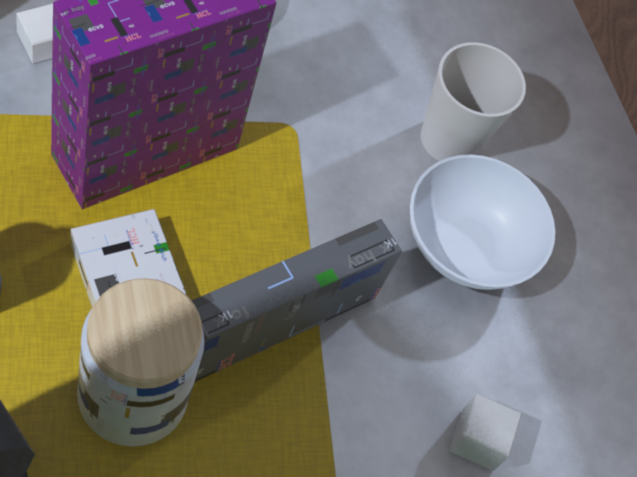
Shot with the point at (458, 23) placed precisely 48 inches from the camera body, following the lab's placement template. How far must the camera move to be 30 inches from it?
18 inches
